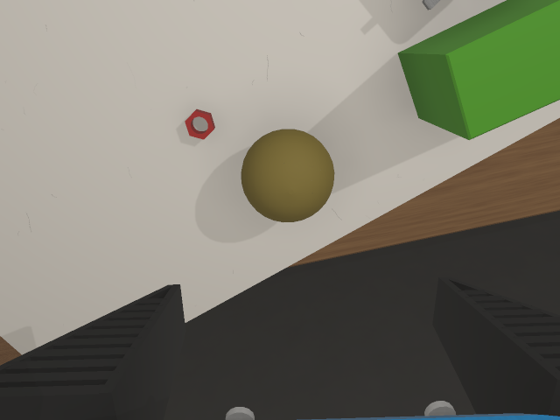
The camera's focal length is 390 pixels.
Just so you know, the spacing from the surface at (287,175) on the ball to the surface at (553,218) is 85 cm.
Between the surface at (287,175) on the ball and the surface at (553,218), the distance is 85 cm.
